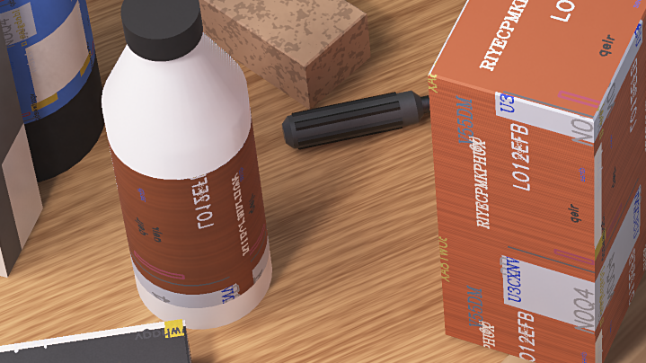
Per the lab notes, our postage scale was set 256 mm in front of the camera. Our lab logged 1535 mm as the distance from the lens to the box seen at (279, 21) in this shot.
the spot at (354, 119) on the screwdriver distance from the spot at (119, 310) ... 149 mm.
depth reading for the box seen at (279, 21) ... 1535 mm.
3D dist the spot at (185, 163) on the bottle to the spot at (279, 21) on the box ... 184 mm.
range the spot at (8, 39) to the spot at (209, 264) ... 139 mm.
